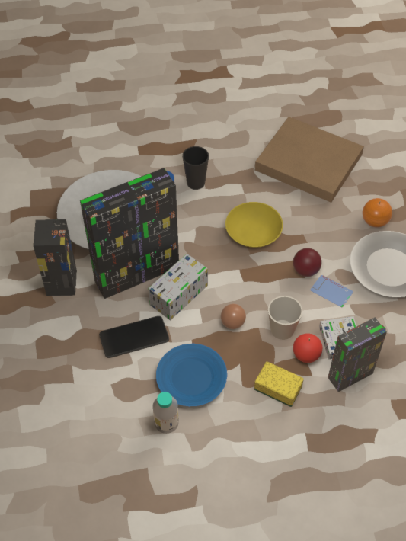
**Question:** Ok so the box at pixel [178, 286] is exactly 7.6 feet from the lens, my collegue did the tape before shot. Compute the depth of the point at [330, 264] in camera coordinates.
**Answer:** 8.1 feet from the camera.

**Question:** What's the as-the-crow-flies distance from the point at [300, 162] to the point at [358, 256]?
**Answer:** Straight line: 1.2 feet.

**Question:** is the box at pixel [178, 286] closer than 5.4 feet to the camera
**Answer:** No.

